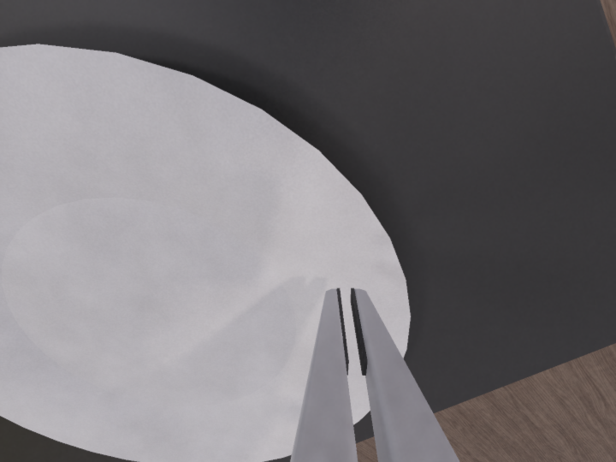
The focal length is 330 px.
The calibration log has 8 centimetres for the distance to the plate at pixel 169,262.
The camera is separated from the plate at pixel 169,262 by 8 centimetres.
